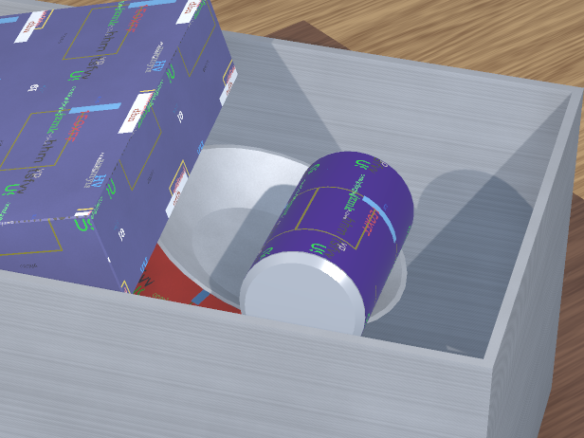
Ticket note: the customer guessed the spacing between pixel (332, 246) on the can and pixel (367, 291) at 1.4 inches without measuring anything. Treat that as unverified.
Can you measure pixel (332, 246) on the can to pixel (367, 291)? 1.2 inches
